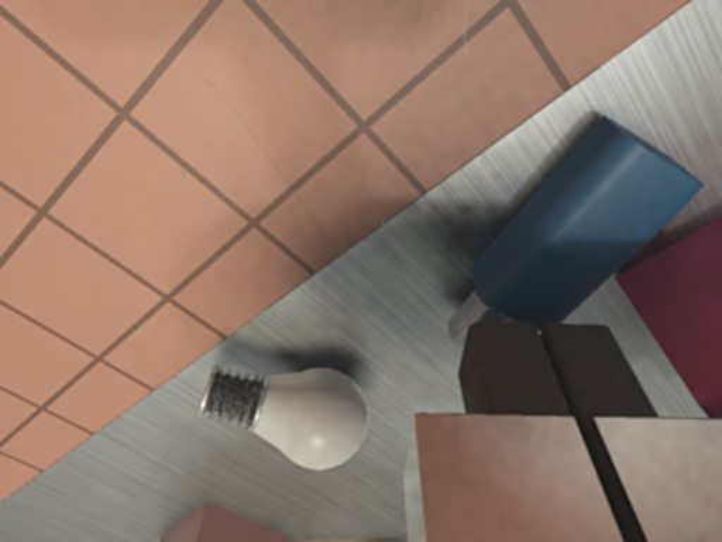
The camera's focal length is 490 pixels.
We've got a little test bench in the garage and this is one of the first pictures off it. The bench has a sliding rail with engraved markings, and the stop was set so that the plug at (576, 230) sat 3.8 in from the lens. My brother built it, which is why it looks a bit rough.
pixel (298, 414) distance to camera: 4.9 in.
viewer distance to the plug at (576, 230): 3.8 in.
